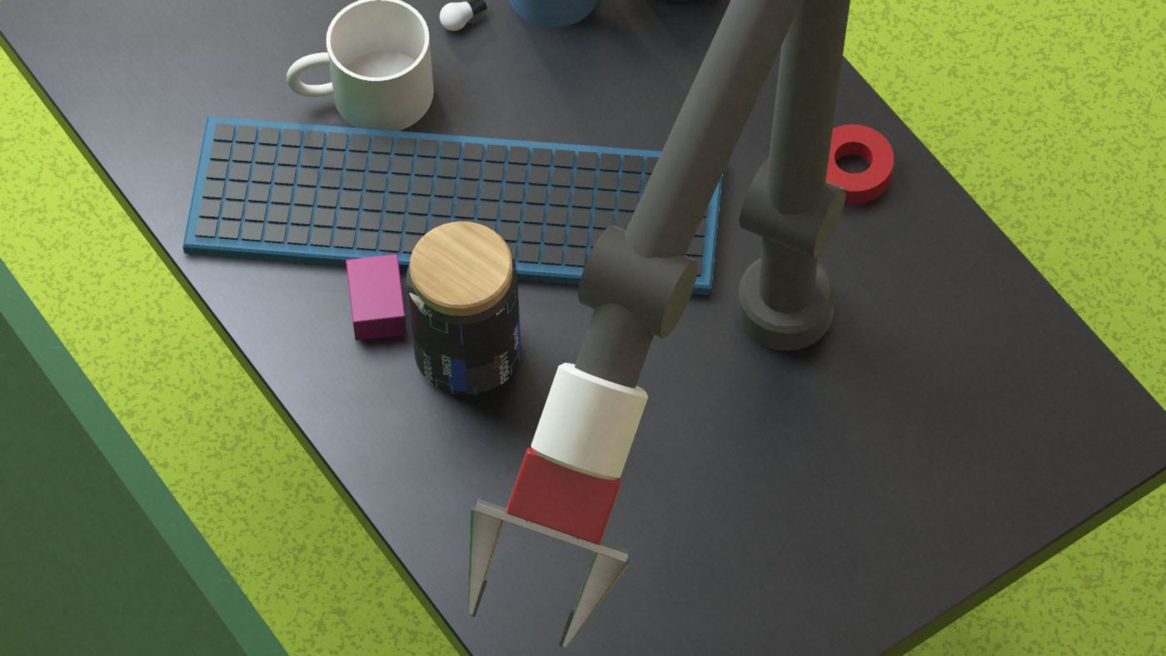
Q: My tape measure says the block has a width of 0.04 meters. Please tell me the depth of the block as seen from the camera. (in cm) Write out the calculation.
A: Physical span: about 4.0 cm, as given
Opposite edges: (351, 300), (401, 294)
Apparent span = sqrt((401 - 351)^2 + (300 - 294)^2) = 50 px
Focal length: about 3520 px
Depth = focal length * physical span / apparent span = 3520 * 4.0 / 50 = 281.6 cm
